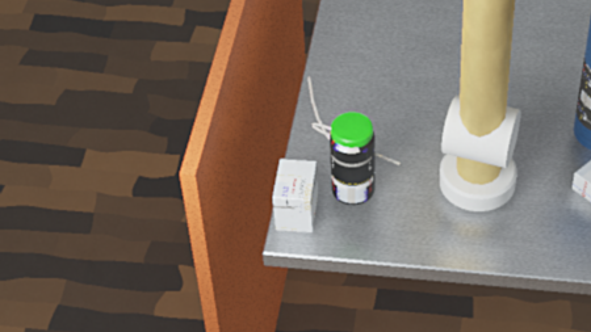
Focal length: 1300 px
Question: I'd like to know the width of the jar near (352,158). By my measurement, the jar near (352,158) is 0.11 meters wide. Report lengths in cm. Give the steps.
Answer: Real size = 11.0 cm, as given
Answer: 11.0 cm
